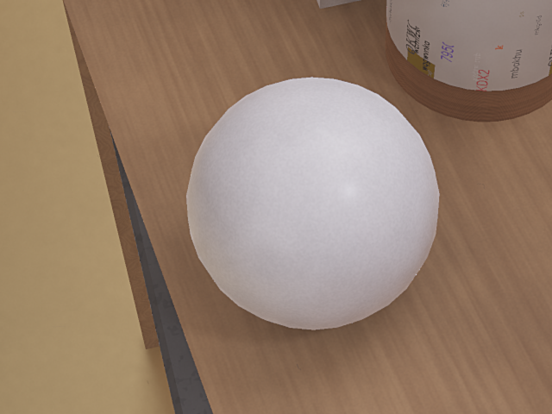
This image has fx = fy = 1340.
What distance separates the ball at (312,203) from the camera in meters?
0.321 metres
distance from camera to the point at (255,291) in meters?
0.334 metres
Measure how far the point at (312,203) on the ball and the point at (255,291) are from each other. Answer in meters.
0.029 metres
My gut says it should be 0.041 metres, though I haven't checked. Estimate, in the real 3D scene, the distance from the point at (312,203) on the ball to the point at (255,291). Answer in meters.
0.029 metres
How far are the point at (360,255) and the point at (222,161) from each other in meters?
0.042 metres
